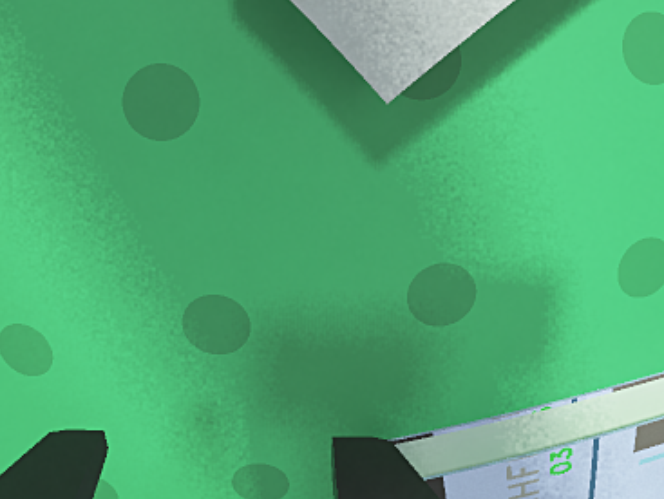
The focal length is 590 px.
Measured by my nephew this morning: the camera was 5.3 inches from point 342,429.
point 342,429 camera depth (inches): 5.3
